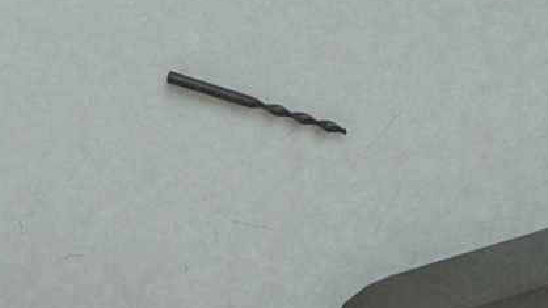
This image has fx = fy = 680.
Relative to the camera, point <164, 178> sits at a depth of 23.3 cm.
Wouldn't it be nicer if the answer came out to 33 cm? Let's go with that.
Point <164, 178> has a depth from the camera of 23.3 cm.
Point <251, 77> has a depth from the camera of 22.1 cm.
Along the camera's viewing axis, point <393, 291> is 26.1 cm out.
